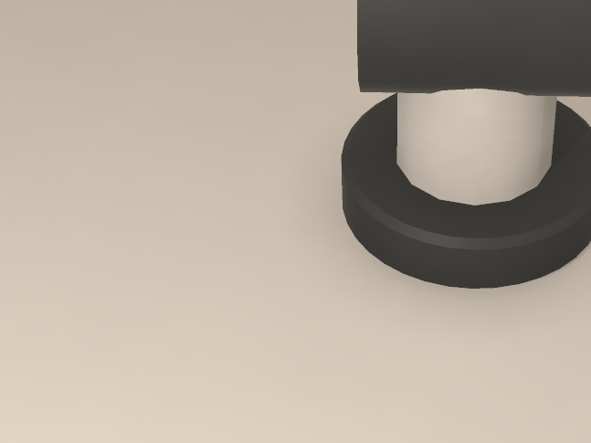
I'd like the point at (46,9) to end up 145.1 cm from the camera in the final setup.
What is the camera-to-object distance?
Roughly 104.5 cm from the viewpoint.
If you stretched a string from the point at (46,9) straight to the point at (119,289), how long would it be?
Estimated: 26.3 cm.
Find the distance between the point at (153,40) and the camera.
It's roughly 101.6 cm from the lens.
